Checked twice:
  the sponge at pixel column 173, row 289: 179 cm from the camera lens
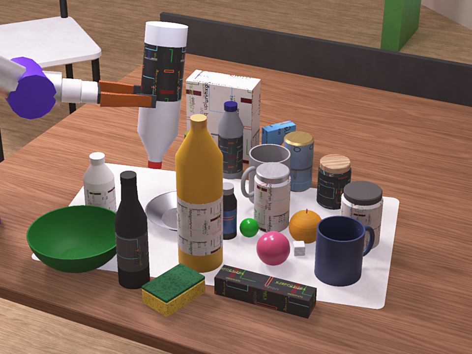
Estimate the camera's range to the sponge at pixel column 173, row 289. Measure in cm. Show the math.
Depth = 179.0 cm (your figure)
There's nothing to calculate: the depth is 179.0 cm.
